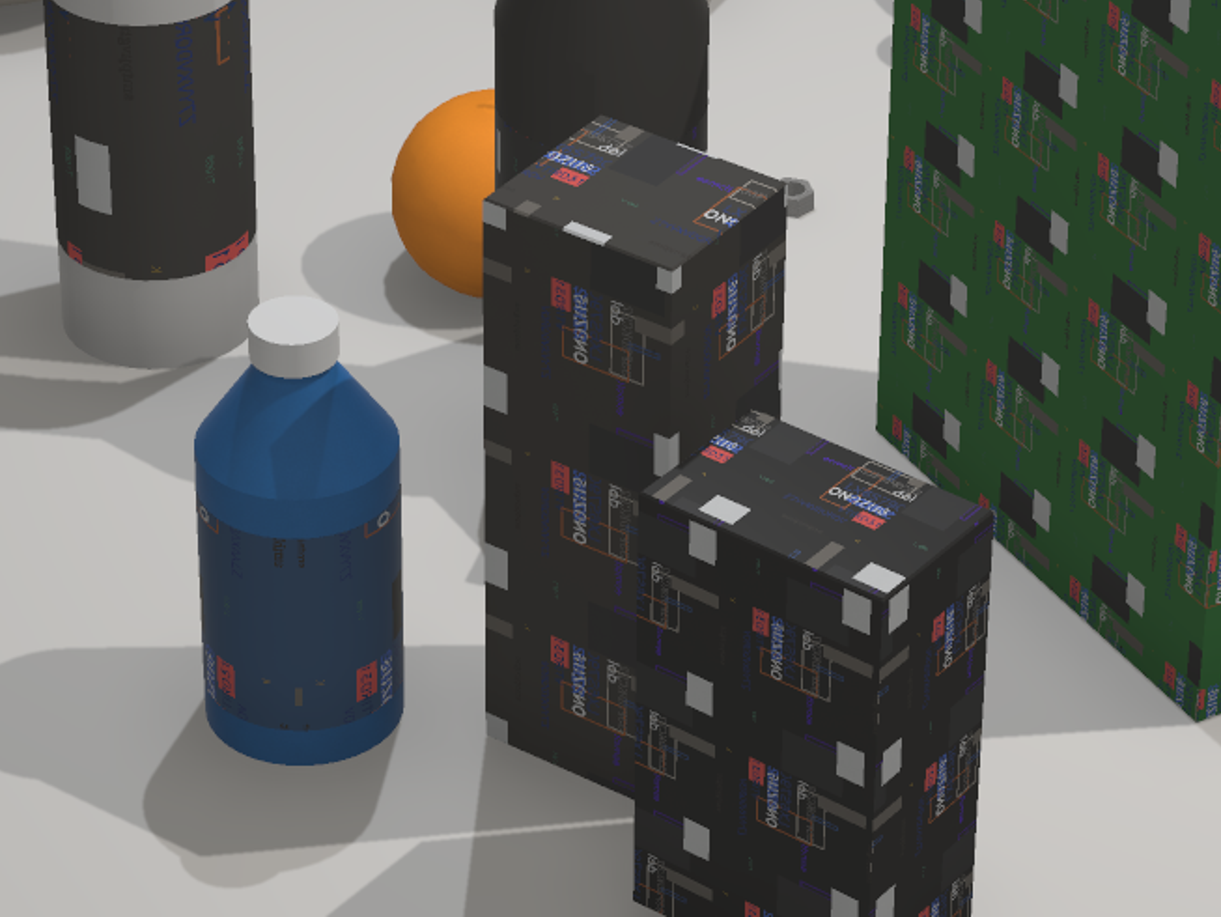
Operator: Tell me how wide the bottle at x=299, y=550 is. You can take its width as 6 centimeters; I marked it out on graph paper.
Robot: 6 centimeters.
